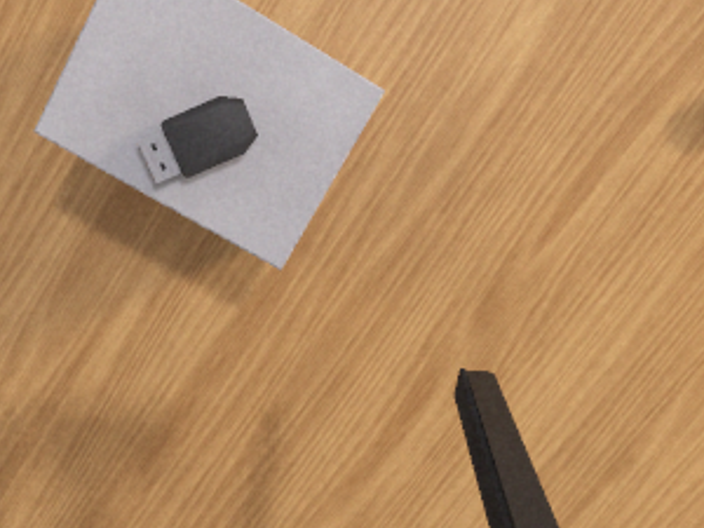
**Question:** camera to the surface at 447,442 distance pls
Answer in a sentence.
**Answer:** The z-distance from the camera to the surface at 447,442 is 0.332 m.

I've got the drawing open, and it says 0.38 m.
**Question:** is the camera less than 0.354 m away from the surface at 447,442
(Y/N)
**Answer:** N.

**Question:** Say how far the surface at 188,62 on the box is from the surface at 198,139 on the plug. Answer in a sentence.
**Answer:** The vector from the surface at 188,62 on the box to the surface at 198,139 on the plug has a length of 0.029 m.

